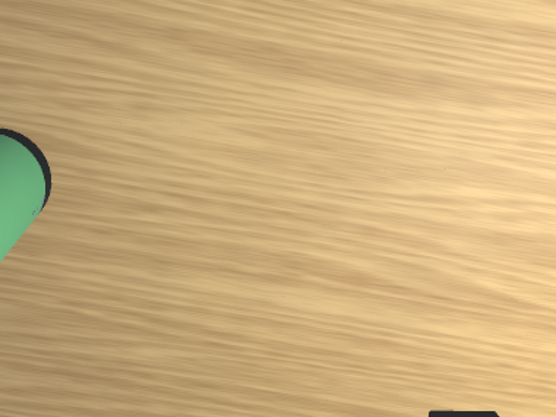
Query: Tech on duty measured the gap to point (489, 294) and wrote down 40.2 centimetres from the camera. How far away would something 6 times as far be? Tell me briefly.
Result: Going by the figure you gave, it's 241.2 centimetres.
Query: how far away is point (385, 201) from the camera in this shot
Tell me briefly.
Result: The depth of point (385, 201) is 37.7 centimetres.
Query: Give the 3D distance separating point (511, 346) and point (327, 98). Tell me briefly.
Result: The distance from point (511, 346) to point (327, 98) is 19.2 centimetres.
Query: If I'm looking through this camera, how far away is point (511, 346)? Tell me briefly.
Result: Seen from the camera, point (511, 346) lies at a depth of 41.4 centimetres.
